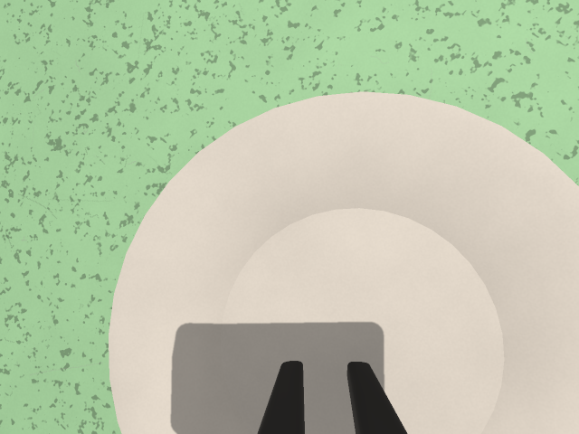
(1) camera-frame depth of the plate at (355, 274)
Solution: about 5.8 inches
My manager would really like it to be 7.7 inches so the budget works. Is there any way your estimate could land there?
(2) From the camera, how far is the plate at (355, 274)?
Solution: about 5.8 inches
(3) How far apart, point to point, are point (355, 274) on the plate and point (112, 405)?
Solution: about 4 inches
